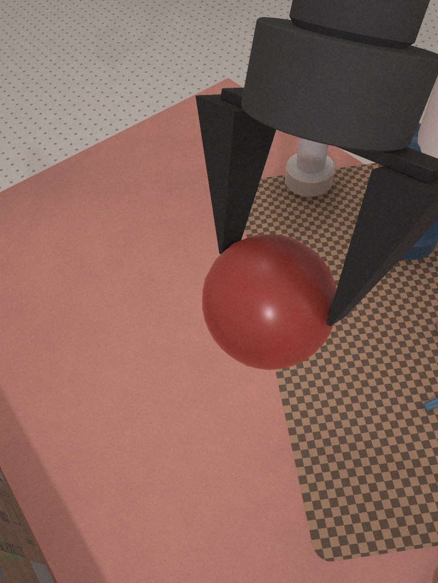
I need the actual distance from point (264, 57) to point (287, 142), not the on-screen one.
Somewhere around 62.2 cm.
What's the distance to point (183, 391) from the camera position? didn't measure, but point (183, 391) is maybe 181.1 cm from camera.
I'd estimate 54 cm.
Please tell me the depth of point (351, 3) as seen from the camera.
The camera is 17.7 cm from point (351, 3).
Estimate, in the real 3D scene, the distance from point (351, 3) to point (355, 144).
5.2 cm
